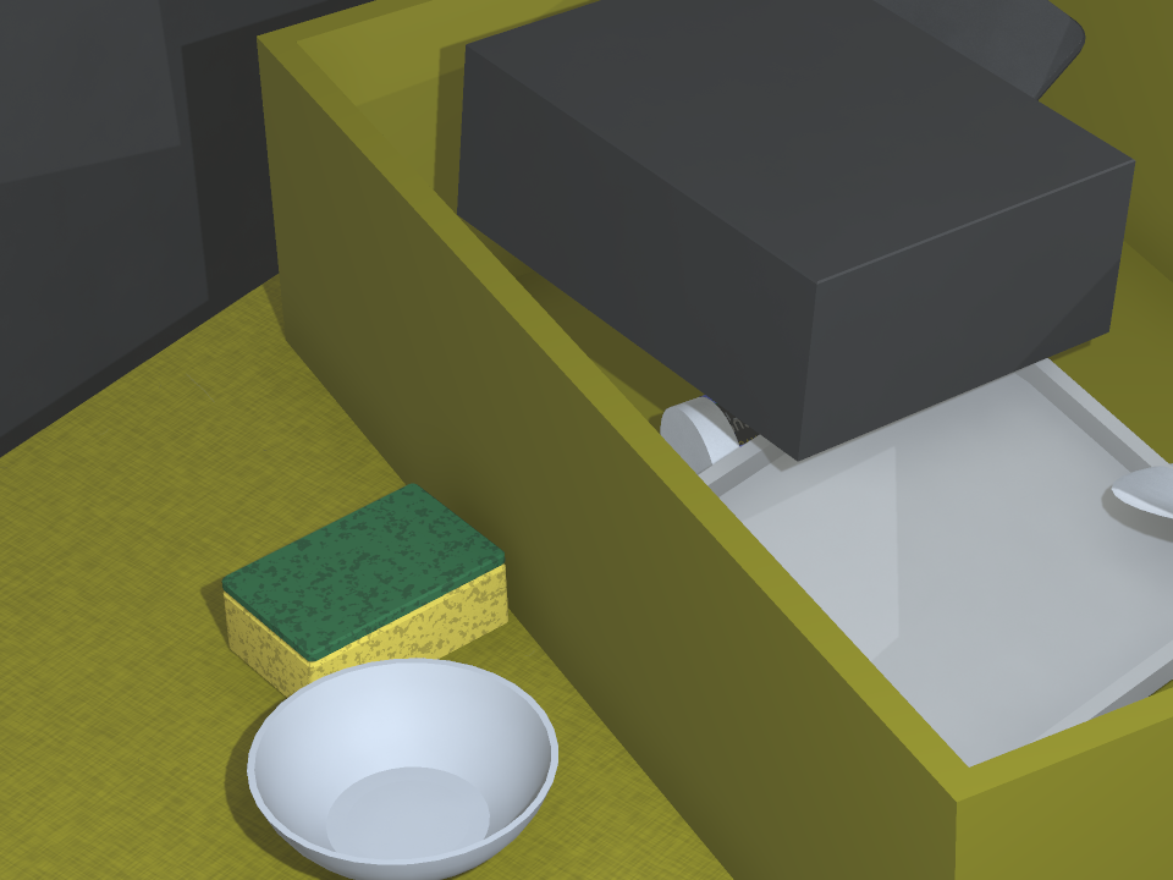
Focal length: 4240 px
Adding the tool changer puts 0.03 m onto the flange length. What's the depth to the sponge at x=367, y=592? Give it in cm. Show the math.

Actual size ~ 11.7 cm
Opposite edges: (244, 660), (488, 539)
Size in the image = sqrt((488 - 244)**2 + (660 - 539)**2) = 272 px
Distance = focal length * actual size / size in the image = 4240 * 11.7 / 272 = 182.4 cm
